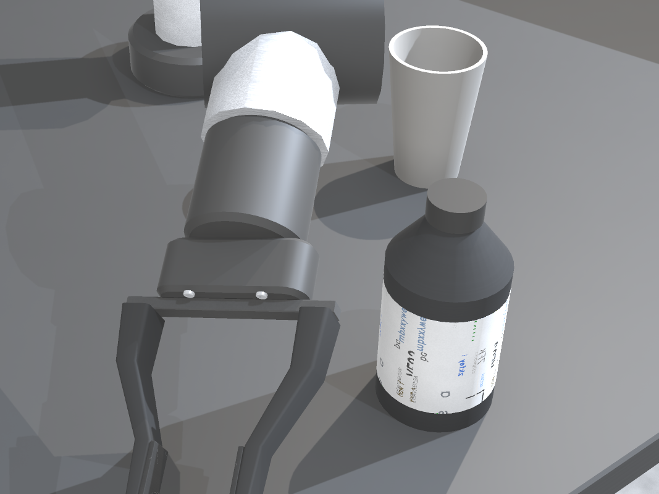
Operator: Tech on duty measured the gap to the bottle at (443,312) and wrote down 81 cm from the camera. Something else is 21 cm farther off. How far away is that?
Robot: That comes to 102 cm.
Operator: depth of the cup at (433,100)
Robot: Measured from the camera, the cup at (433,100) is 106.2 cm away.
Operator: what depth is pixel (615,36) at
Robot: Along the camera's viewing axis, pixel (615,36) is 139.3 cm out.
